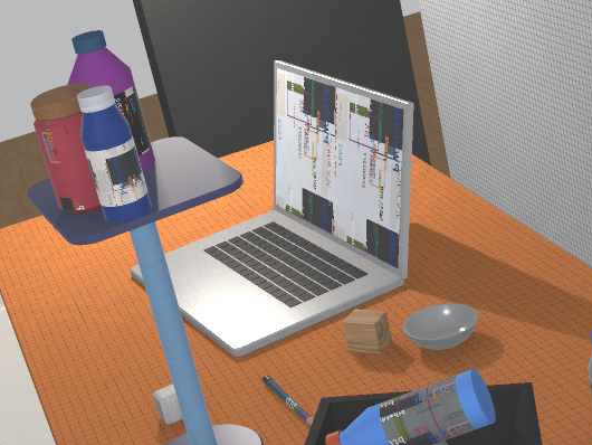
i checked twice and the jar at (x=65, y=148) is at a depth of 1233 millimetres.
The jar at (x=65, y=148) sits 1233 millimetres from the camera.
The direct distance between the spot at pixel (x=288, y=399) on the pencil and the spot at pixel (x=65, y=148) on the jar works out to 425 millimetres.
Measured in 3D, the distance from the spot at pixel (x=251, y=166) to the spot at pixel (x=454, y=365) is 826 millimetres.
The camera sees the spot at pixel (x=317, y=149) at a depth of 1878 millimetres.
